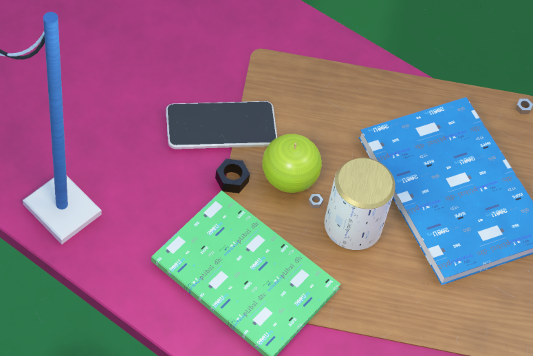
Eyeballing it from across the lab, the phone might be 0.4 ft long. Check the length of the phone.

I'd put the phone at 0.5 ft.

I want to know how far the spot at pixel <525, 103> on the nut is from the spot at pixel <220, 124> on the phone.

They're about 1.4 ft apart.

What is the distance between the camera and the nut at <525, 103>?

Looks like 5.9 ft.

